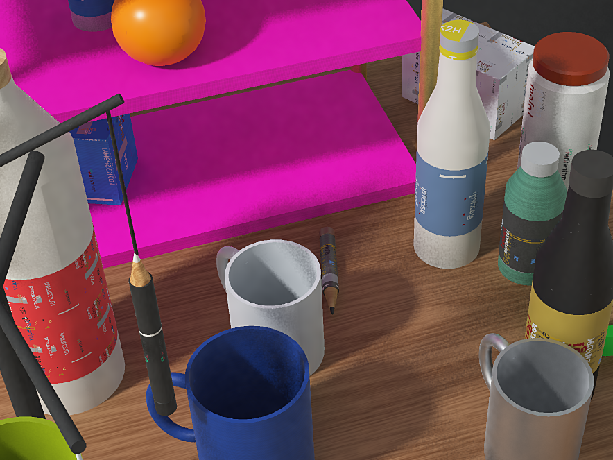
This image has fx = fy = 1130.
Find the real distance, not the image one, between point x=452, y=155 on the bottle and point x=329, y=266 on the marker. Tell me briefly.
Somewhere around 6.1 inches.
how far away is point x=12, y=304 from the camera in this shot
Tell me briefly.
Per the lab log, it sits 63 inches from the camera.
That's 63 inches.
